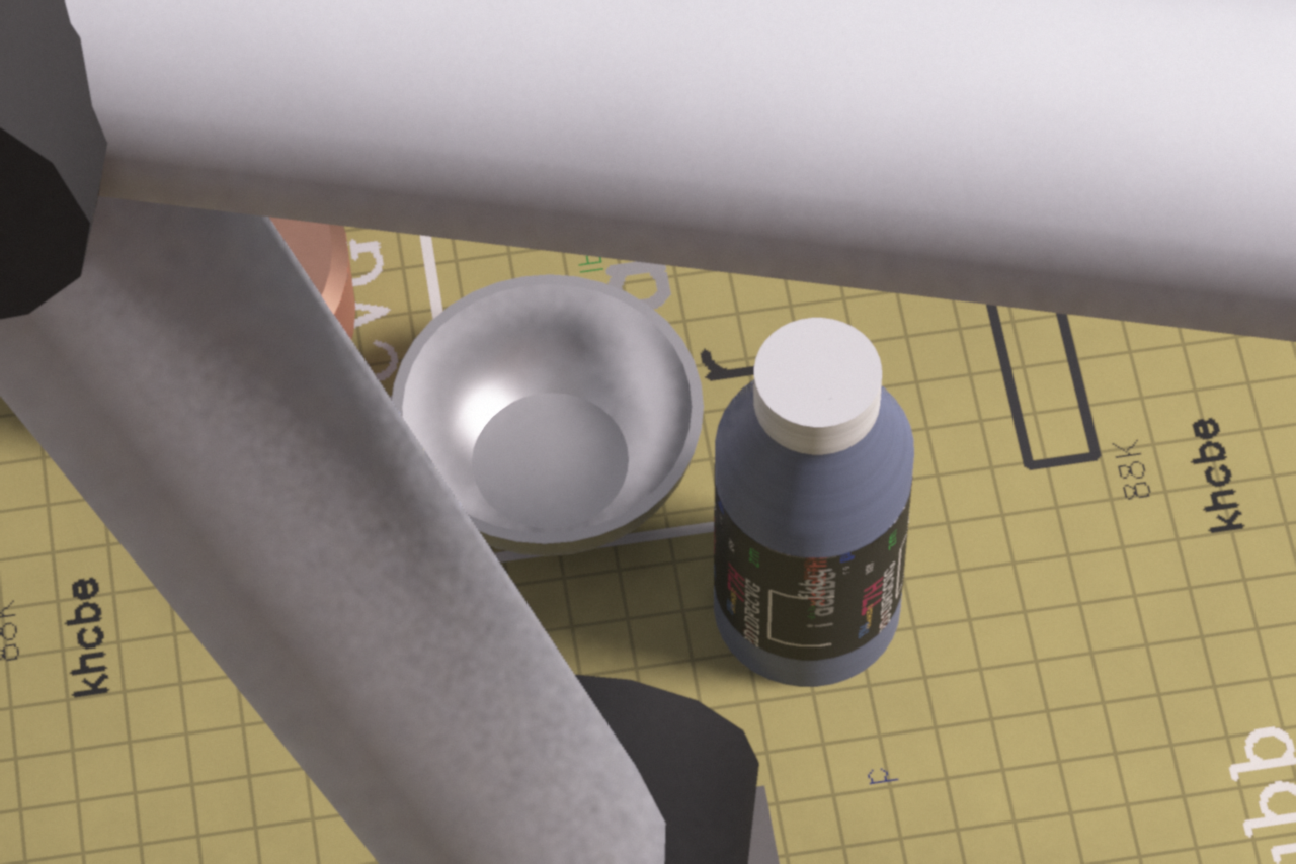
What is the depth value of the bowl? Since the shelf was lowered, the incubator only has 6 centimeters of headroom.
113.3 centimeters.
